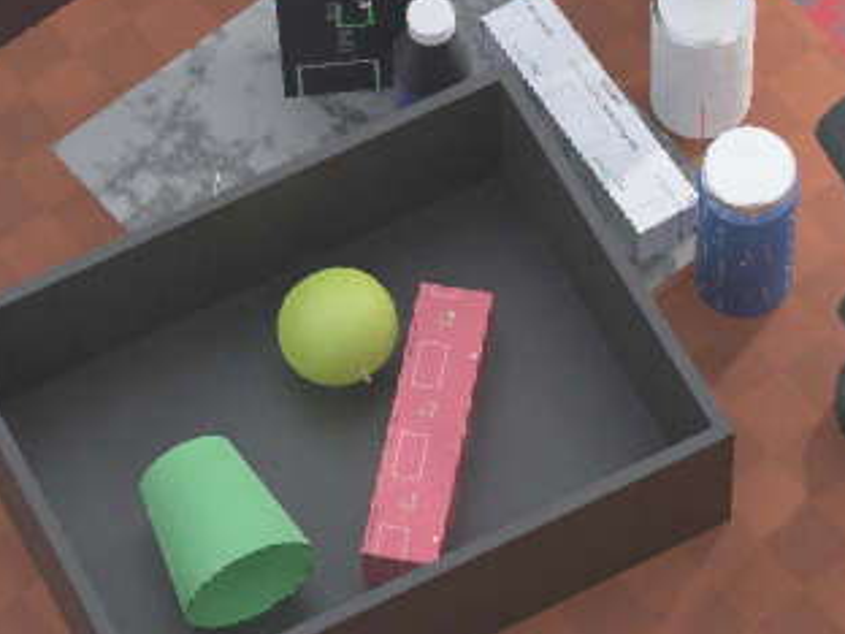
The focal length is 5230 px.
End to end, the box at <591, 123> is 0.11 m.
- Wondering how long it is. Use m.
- It's 0.11 m long.
